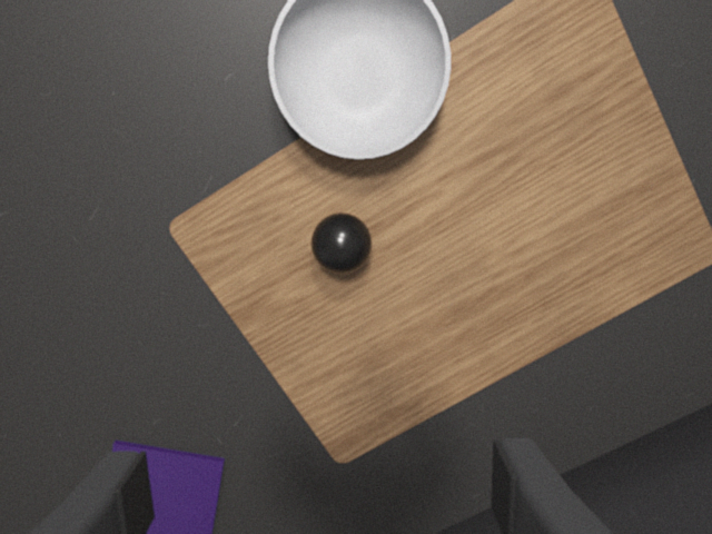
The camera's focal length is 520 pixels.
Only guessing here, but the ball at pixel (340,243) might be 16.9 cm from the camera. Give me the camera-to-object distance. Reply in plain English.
The distance between the lens and the ball at pixel (340,243) is 34.2 cm.
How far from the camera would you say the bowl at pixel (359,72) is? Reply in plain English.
The bowl at pixel (359,72) sits 35.1 cm from the camera.
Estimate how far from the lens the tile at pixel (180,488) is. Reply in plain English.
The tile at pixel (180,488) sits 43.3 cm from the camera.
